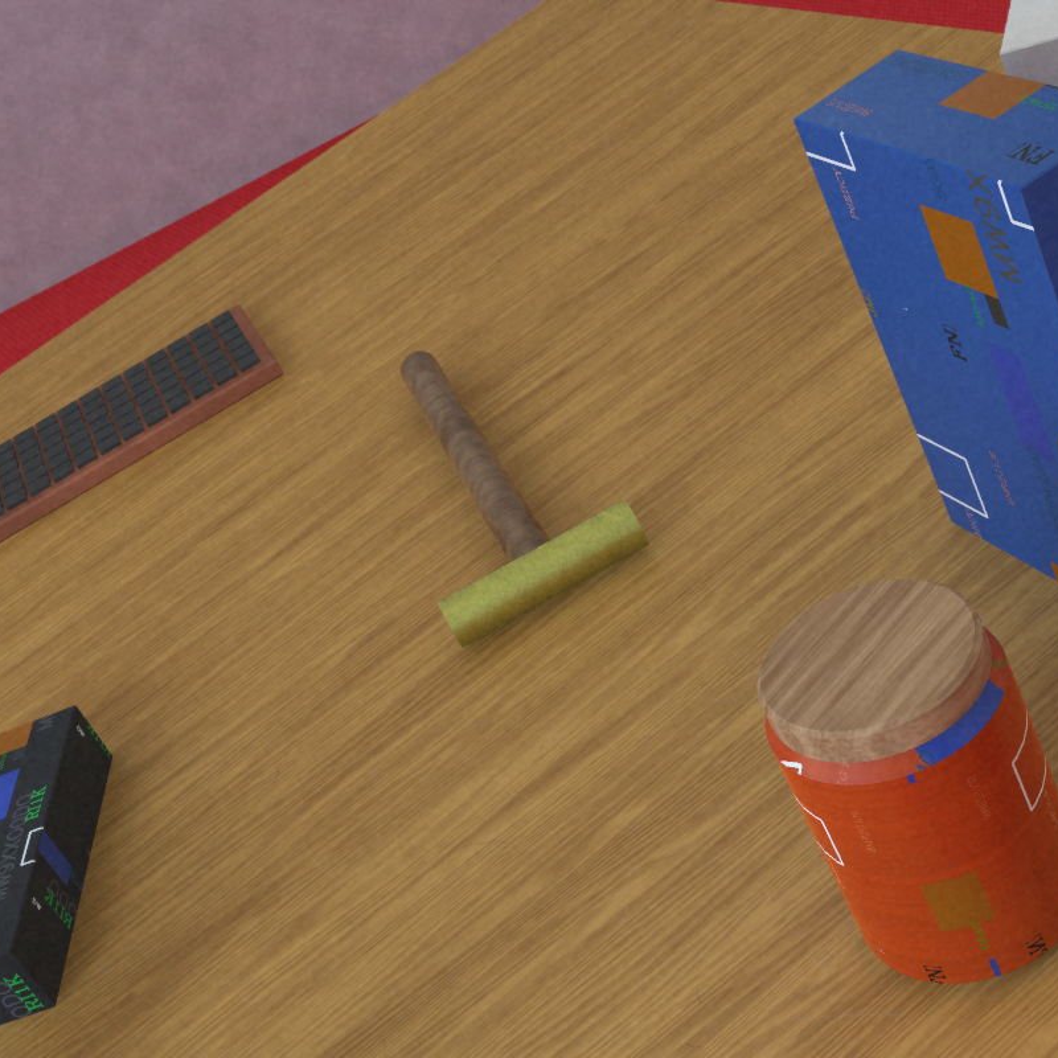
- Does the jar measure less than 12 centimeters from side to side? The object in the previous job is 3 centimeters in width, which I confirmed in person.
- Yes
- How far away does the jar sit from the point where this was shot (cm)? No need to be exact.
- 65 centimeters
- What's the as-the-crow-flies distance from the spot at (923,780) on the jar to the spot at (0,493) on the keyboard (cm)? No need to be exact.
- 90 centimeters
